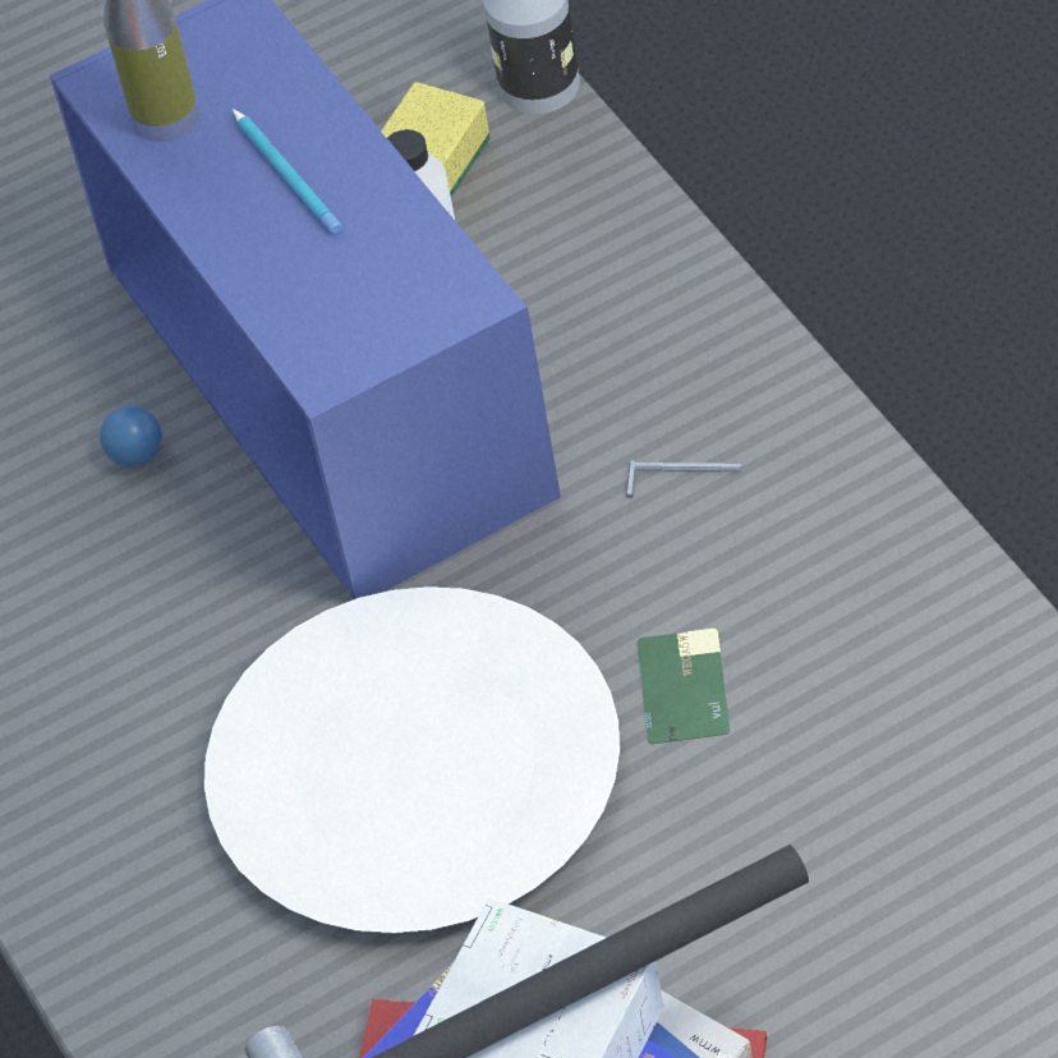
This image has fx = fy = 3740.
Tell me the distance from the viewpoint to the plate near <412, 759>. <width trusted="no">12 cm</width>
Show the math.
Real size ≈ 26.7 cm
Edges: (208, 806), (614, 712)
Size in pixels = √((614 − 208)² + (806 − 712)²) = 417 px
Distance = focal length × real size ÷ size in pixels = 3740 × 26.7 ÷ 417 = 239.5 cm
